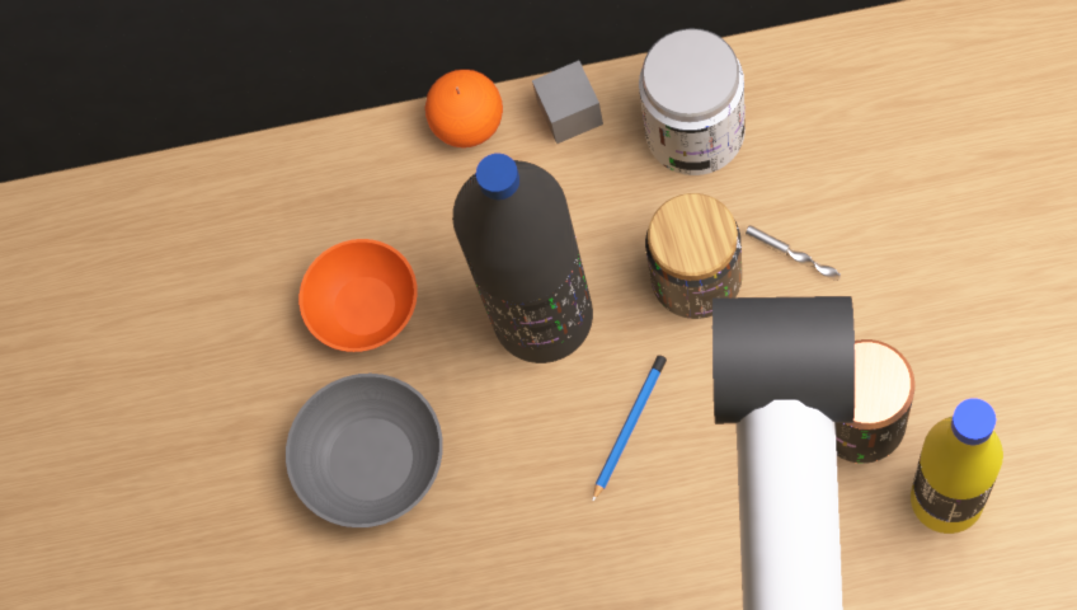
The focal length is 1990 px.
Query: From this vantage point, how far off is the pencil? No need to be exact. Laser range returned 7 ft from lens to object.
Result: 7 ft
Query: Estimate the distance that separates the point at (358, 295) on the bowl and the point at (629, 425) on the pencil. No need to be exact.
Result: Roughly 1 ft
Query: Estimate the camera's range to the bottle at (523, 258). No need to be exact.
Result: Roughly 6 ft
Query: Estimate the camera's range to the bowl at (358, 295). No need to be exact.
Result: Roughly 7 ft
